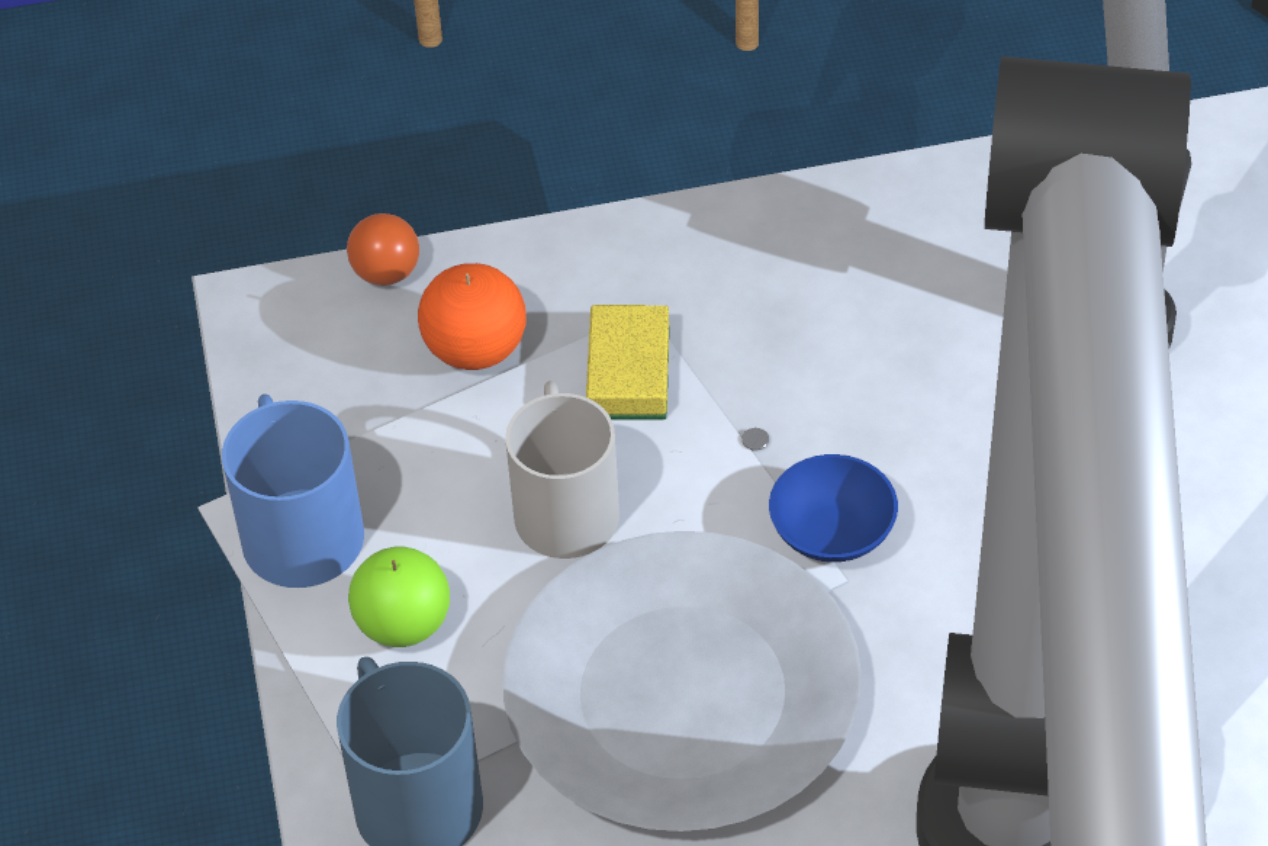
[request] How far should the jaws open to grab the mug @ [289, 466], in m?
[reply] My estimate is 0.09 meters.
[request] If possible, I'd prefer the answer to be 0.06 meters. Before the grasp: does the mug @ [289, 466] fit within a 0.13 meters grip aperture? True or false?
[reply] True.
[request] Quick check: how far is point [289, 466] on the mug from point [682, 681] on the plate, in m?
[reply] approx 0.34 meters
